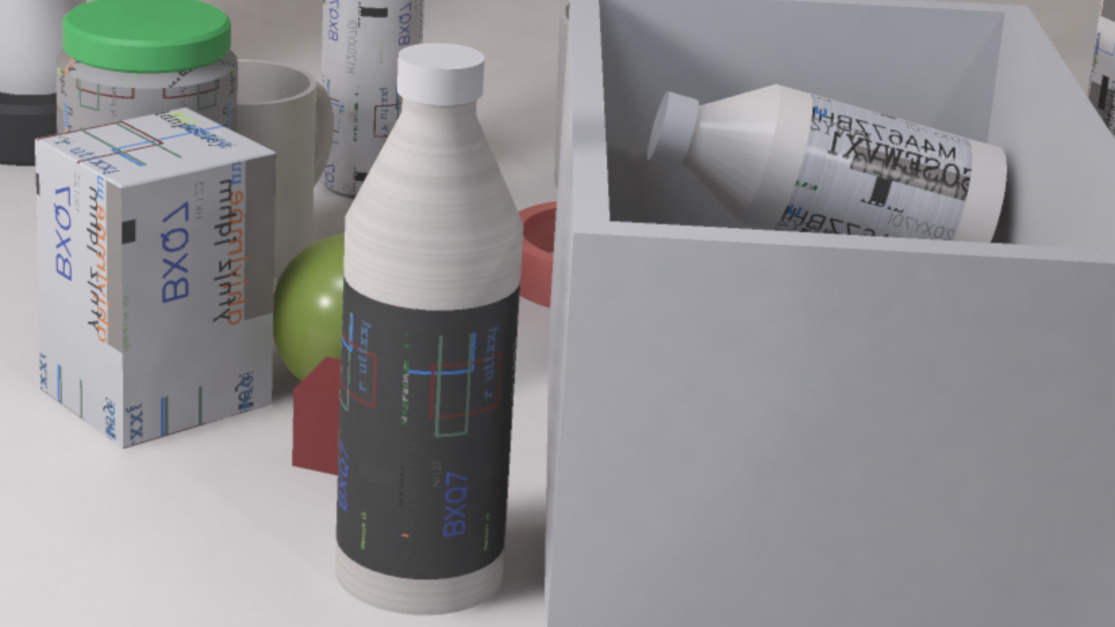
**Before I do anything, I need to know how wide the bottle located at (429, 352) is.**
approx. 62 millimeters

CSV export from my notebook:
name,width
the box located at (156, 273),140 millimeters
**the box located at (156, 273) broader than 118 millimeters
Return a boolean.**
true

